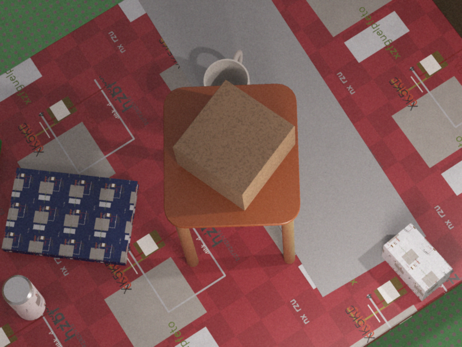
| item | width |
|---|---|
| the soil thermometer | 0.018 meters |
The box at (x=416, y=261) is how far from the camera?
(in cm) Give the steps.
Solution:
Physical size ≈ 11.6 cm
Edge pixels: (394, 236), (438, 286)
Size in pixels = sqrt((438 - 394)^2 + (286 - 236)^2) = 67 px
Focal length ≈ 1400 px
Depth = focal length * physical size / size in pixels = 1400 * 11.6 / 67 = 242.4 cm
